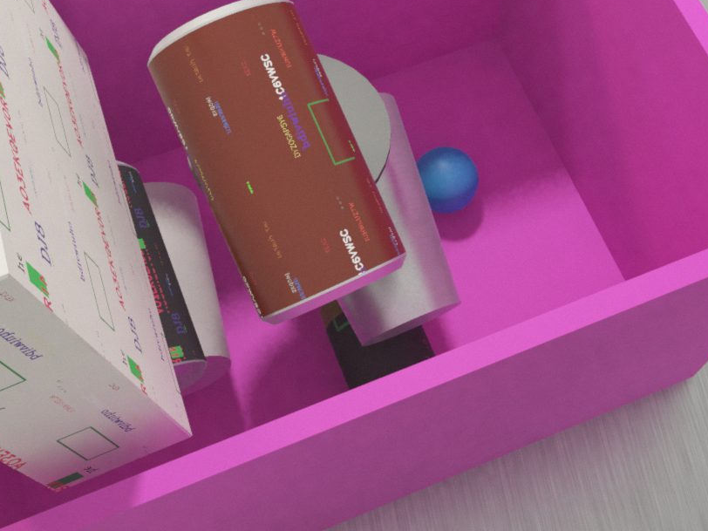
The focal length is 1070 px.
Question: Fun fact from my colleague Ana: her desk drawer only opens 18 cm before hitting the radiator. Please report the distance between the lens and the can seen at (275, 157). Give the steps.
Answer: Actual size ≈ 12.1 cm
Endpoints: (210, 12), (338, 297)
Size in pixels = √((338 - 210)² + (297 - 12)²) = 312 px
Depth = focal length × actual size / size in pixels = 1070 × 12.1 / 312 = 41.5 cm
